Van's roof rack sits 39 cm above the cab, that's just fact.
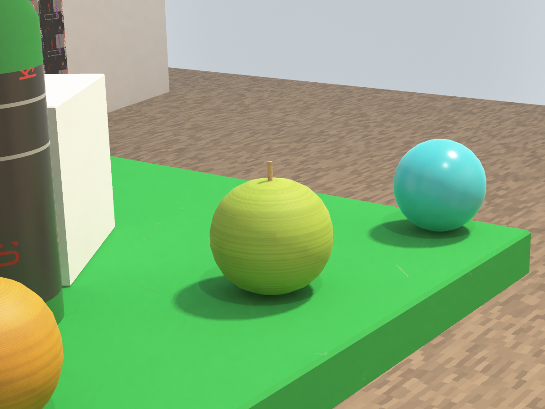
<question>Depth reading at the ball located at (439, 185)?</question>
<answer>The ball located at (439, 185) sits about 60.5 cm away.</answer>
